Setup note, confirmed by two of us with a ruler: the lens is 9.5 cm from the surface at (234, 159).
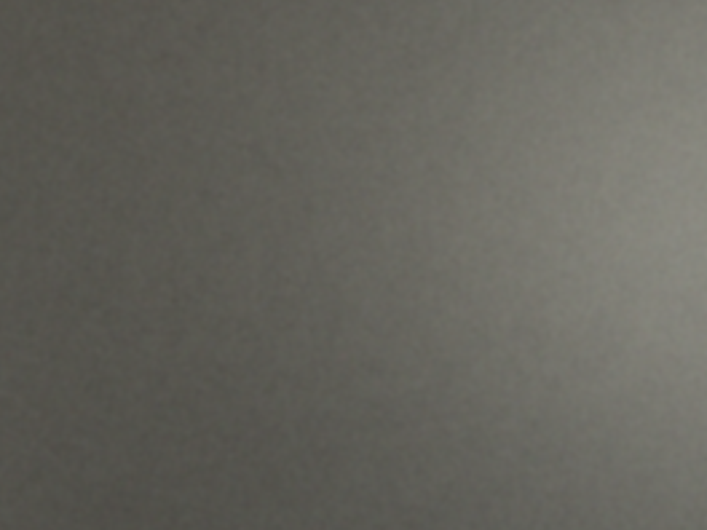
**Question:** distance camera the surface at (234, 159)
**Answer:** 9.5 cm

